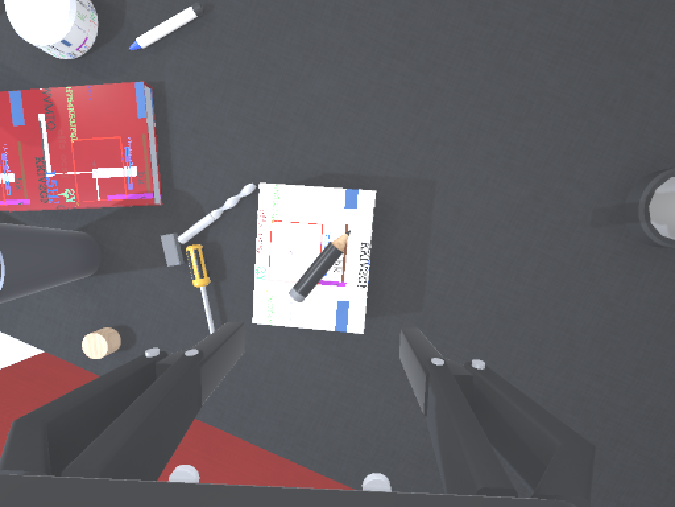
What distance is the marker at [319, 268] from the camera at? Around 28.6cm
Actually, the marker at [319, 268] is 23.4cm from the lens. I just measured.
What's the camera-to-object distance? 23.4cm
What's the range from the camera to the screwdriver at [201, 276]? Around 28.4cm
